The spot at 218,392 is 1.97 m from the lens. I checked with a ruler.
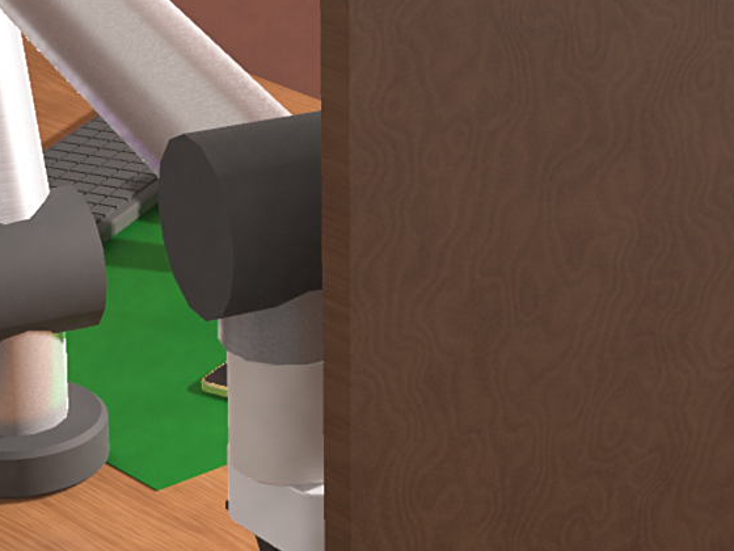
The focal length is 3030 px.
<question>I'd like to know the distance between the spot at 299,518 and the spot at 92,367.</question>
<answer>0.58 m</answer>
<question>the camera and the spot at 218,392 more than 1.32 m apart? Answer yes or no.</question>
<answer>Yes</answer>
